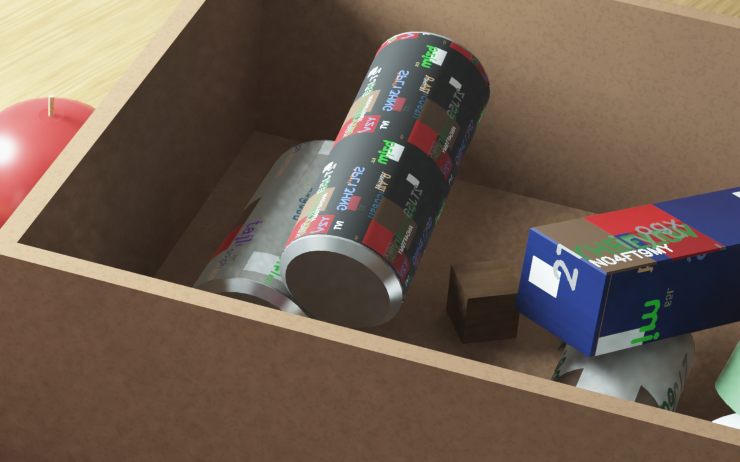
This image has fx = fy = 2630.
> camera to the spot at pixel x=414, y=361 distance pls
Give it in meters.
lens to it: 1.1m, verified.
1.1m
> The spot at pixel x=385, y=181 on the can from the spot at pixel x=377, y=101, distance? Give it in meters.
0.05m
